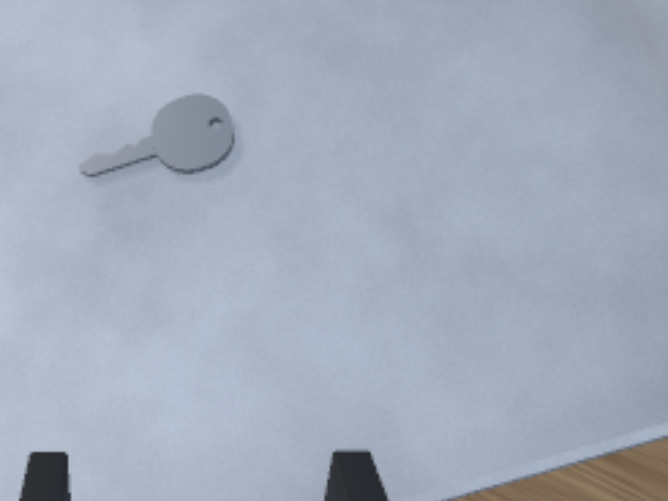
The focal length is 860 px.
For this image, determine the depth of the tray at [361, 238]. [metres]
0.243 metres.
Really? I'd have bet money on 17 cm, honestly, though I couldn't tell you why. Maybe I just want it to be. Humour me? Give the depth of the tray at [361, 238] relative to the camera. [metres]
0.243 metres.
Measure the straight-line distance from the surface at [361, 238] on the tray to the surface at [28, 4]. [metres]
0.133 metres.
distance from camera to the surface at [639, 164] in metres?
0.251 metres.
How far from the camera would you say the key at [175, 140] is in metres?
0.249 metres.
